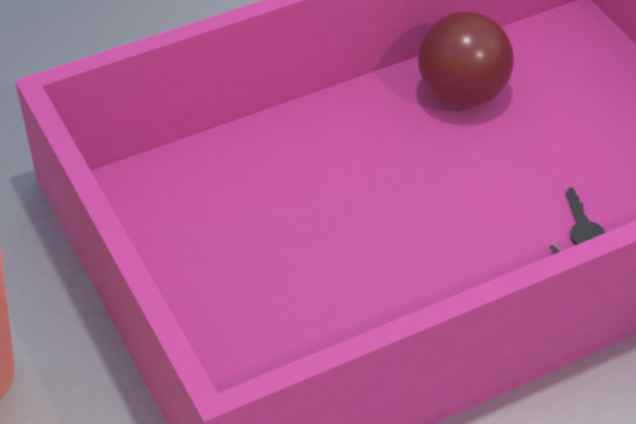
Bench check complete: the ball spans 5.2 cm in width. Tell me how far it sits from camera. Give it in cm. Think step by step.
Real size ≈ 5.2 cm (given)
Edge pixels: (423, 80), (507, 38)
Apparent size = √((507 - 423)² + (80 - 38)²) = 94 px
Focal length ≈ 1620 px
Depth = focal length · real size / apparent size = 1620 · 5.2 / 94 = 89.6 cm
